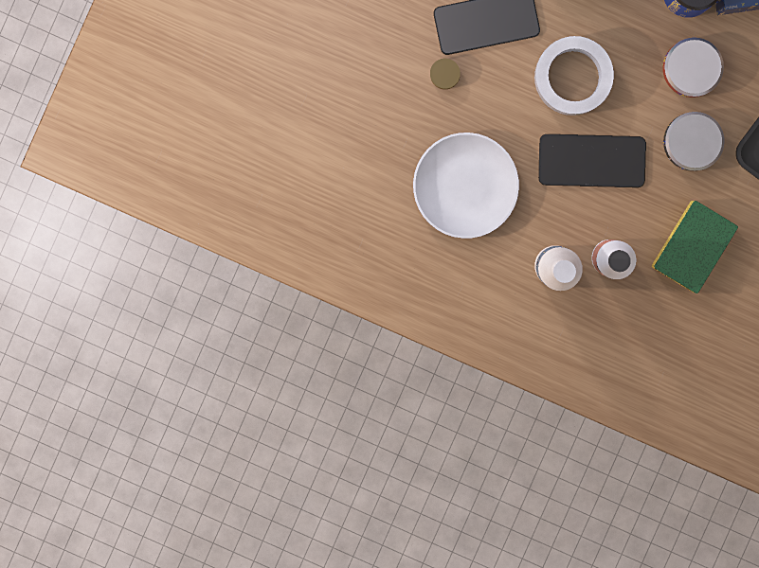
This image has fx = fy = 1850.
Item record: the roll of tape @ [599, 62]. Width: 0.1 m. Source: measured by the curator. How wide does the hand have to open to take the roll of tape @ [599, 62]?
0.1 m
